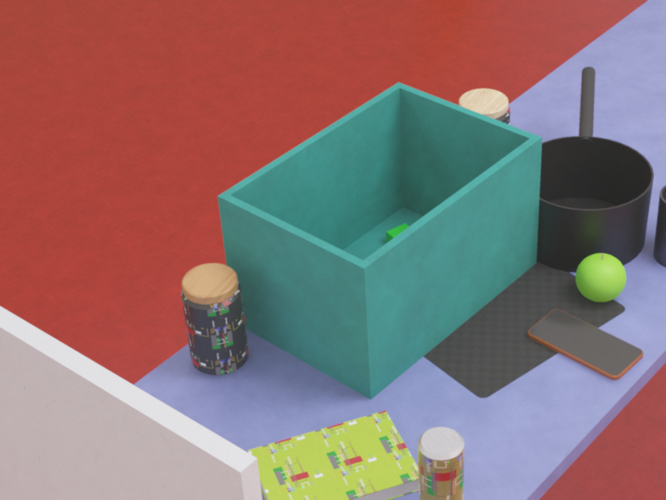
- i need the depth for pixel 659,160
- roughly 2.2 metres
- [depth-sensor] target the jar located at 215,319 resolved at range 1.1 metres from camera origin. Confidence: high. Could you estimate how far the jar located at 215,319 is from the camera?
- 1.1 metres
